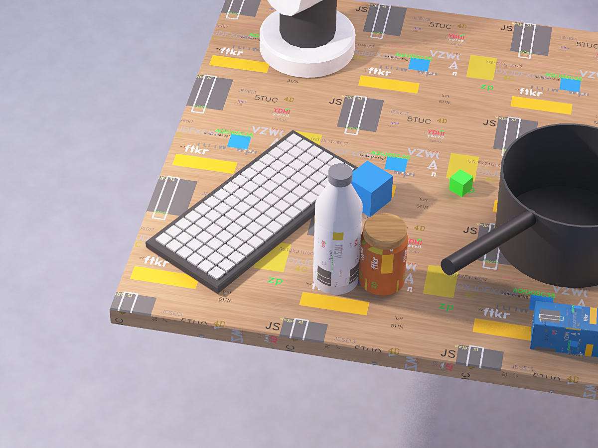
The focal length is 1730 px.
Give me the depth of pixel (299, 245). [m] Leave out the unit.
2.32

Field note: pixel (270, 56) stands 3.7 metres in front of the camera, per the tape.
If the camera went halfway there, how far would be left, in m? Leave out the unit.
1.85

